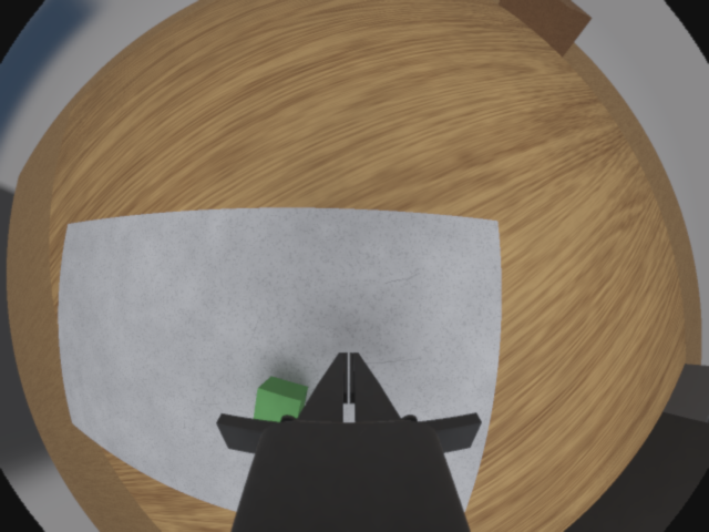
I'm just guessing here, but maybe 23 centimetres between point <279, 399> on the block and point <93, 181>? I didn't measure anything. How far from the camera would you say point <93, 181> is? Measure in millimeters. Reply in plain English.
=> About 152mm.
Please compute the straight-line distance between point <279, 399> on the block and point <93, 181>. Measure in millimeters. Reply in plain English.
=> About 284mm.
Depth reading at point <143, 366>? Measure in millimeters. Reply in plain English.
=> That's 130mm.
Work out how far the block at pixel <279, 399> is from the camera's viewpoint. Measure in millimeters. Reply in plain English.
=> Around 109mm.
